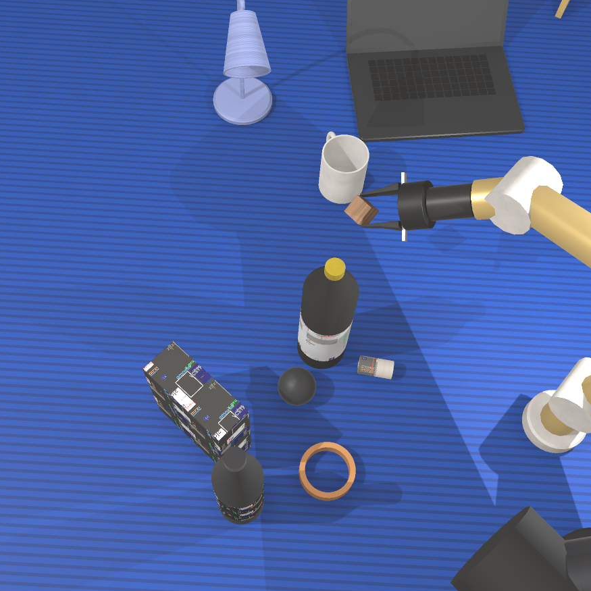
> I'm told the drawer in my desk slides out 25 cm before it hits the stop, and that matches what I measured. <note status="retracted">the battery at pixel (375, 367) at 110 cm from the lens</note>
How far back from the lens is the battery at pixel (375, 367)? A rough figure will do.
I'd say 134 cm.
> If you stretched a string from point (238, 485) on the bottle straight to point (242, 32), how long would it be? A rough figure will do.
roughly 68 cm
